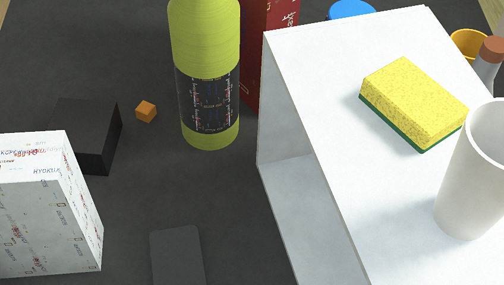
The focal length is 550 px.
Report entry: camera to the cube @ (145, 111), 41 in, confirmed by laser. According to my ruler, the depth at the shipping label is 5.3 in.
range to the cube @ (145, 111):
41 in
